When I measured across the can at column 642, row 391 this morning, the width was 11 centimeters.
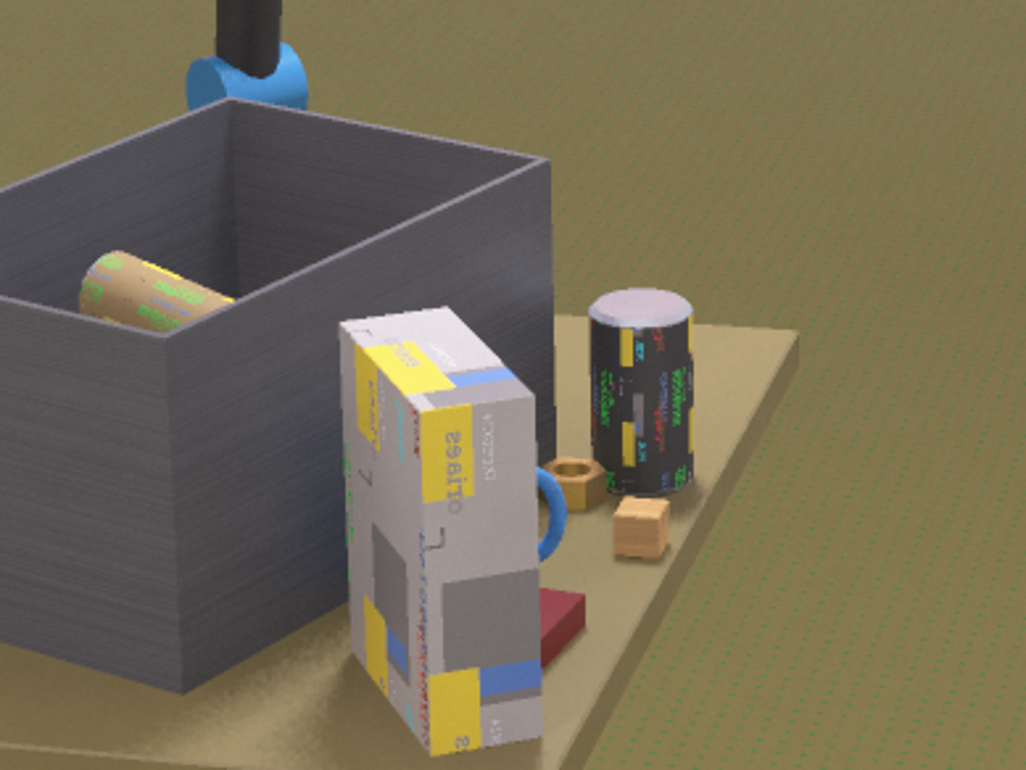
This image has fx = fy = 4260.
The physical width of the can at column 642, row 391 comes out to 11 centimeters.
